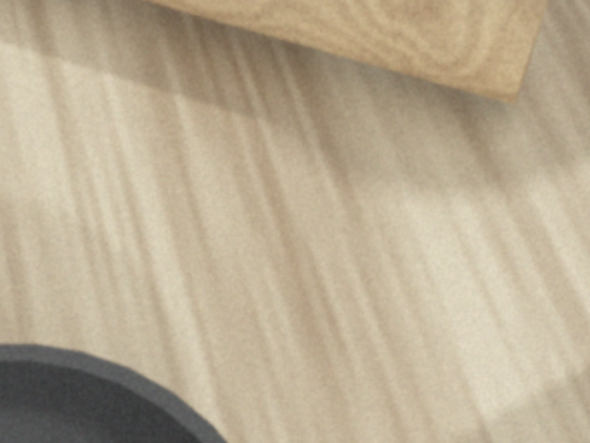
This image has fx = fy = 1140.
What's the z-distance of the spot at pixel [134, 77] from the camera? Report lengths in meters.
0.23

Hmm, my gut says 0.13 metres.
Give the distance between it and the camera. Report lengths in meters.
0.23

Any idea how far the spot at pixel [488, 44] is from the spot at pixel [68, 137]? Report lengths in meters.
0.08

